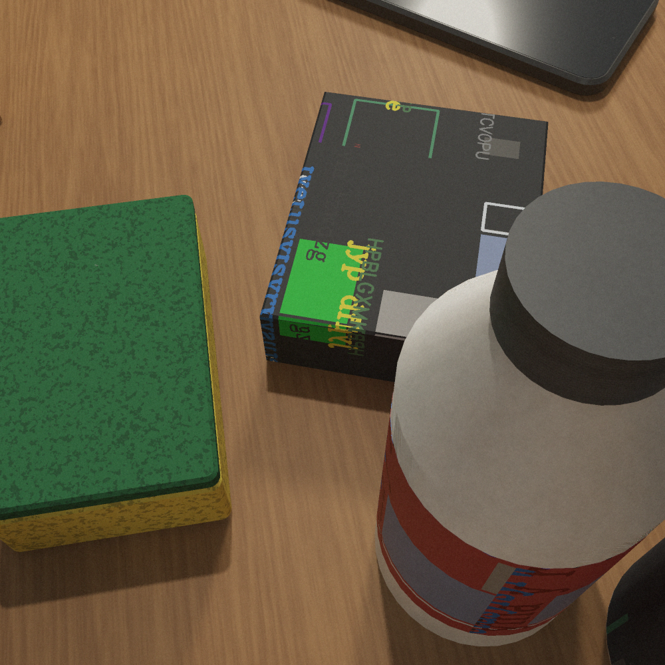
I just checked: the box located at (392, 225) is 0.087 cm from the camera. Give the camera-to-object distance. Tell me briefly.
I think there's been a mix-up: it looks like 24 cm, not 0.087 cm.

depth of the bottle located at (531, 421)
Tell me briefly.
About 11.8 cm from the camera.

